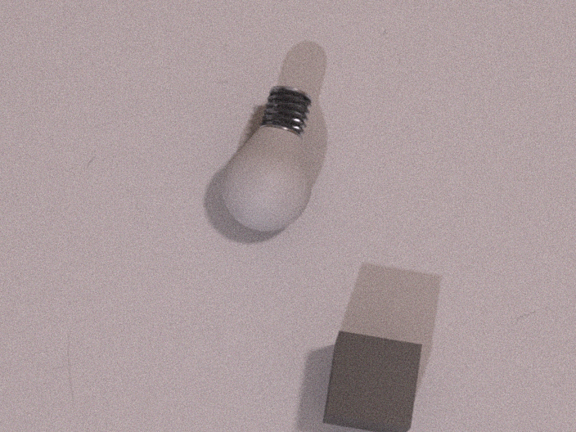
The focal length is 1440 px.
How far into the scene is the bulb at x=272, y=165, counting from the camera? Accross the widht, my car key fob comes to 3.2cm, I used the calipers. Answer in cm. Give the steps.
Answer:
Physical span ~ 2.7 cm
Edge pixels: (232, 157), (305, 158)
Span in the image = sqrt((305 - 232)**2 + (158 - 157)**2) = 73 px
Distance from the camera = focal length * physical span / span in the image = 1440 * 2.7 / 73 = 53.3 cm
